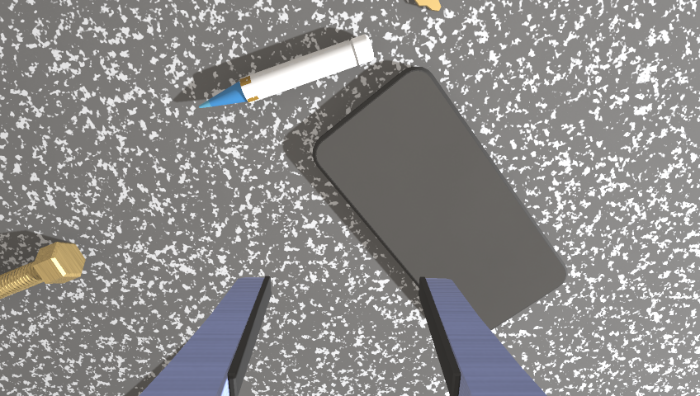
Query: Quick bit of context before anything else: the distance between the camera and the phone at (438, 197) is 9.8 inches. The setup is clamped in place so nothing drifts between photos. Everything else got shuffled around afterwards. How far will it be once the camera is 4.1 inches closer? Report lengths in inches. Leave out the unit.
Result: 5.7
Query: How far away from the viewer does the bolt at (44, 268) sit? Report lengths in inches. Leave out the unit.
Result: 9.6
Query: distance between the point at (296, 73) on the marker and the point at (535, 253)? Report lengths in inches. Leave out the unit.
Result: 7.3
